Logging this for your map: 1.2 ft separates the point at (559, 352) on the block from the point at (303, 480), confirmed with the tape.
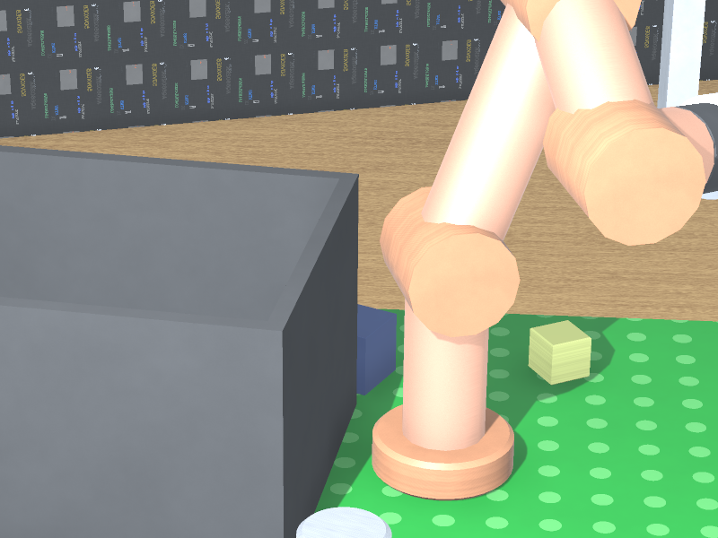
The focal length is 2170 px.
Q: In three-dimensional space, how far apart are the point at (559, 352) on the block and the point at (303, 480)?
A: 1.2 ft
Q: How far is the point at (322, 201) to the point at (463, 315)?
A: 0.7 ft
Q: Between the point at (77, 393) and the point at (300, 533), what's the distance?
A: 0.8 ft
